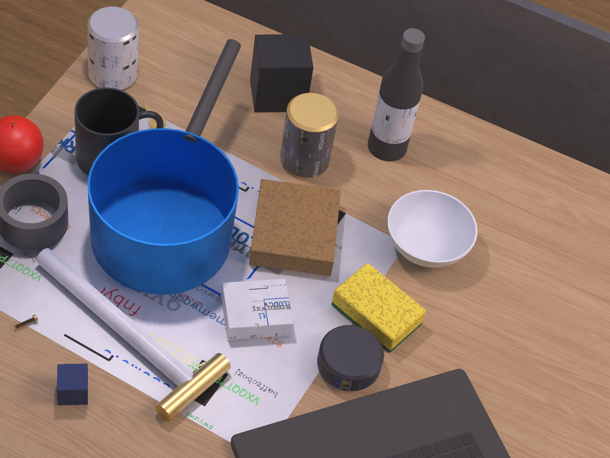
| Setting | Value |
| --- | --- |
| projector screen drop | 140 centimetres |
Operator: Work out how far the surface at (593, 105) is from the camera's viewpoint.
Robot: Approx. 216 centimetres
